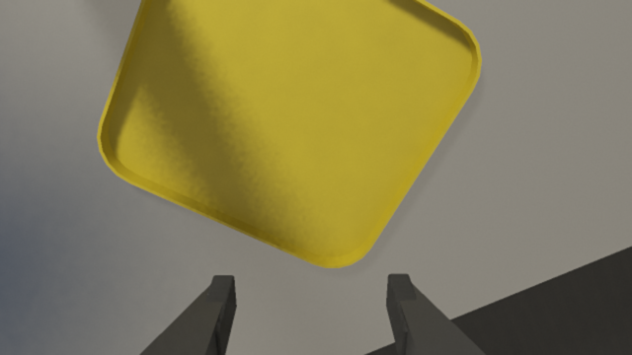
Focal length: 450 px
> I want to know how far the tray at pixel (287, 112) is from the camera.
approximately 42.9 centimetres
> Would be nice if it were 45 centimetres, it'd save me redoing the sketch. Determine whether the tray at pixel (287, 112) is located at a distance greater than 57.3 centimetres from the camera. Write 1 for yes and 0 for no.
0
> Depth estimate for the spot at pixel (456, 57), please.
approximately 40.9 centimetres
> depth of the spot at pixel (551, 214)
approximately 47.1 centimetres
